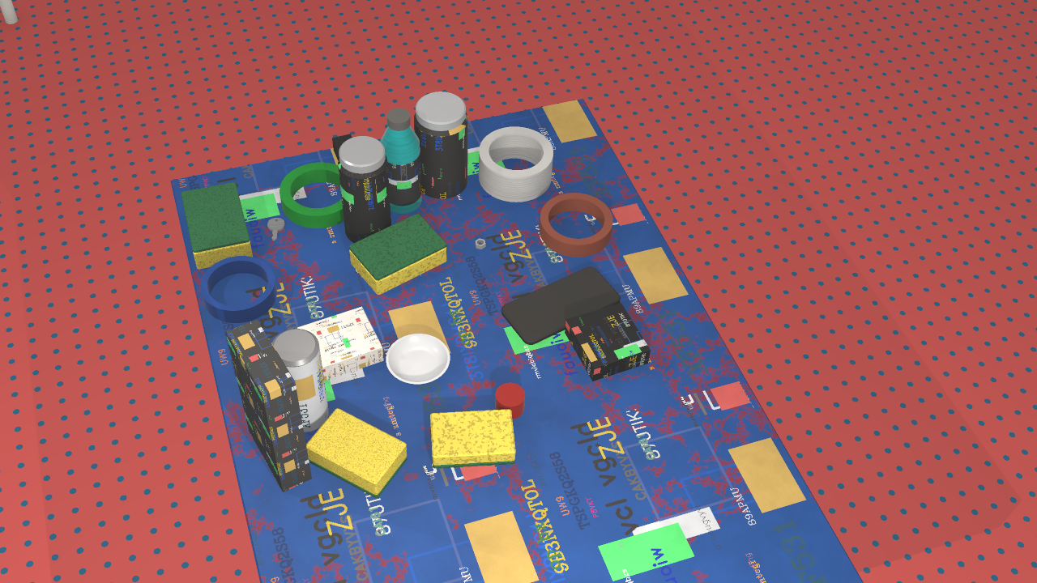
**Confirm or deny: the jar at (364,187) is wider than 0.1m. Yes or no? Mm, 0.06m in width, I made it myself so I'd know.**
no

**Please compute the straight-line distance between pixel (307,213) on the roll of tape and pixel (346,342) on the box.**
I get 0.24m.

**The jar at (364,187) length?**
0.14m end to end.

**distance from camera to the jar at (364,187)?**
That's 1.52m.

